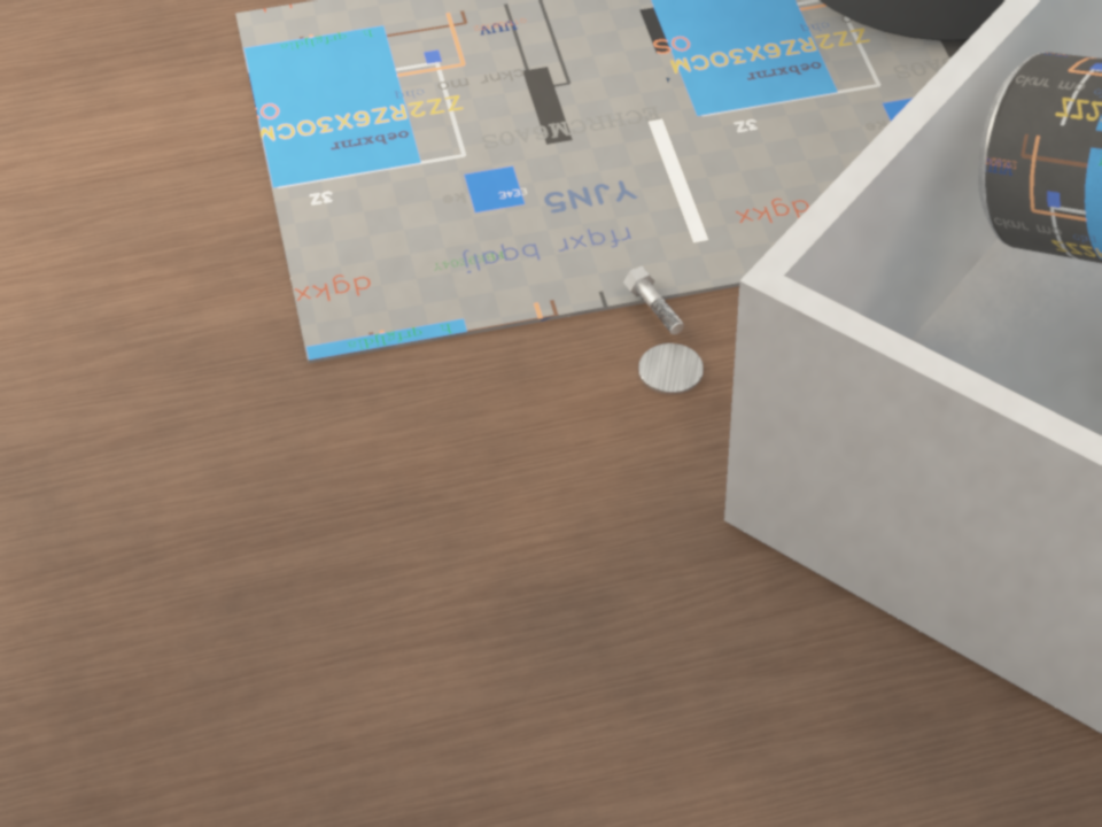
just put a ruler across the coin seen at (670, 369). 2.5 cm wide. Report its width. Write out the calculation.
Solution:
Real size: about 2.5 cm (as stated)
There's nothing to calculate: the width is 2.5 cm.
